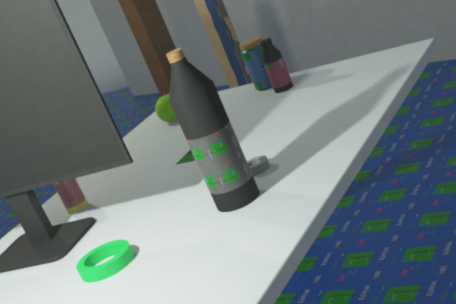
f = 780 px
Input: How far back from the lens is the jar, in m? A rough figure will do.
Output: Looks like 2.1 m.
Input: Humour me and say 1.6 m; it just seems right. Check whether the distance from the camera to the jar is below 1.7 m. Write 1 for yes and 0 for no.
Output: 0
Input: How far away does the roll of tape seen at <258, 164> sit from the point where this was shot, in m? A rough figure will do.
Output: Looks like 1.6 m.
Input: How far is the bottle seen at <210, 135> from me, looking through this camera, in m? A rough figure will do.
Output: Roughly 1.4 m.
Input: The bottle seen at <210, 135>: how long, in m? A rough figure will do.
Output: About 0.3 m.
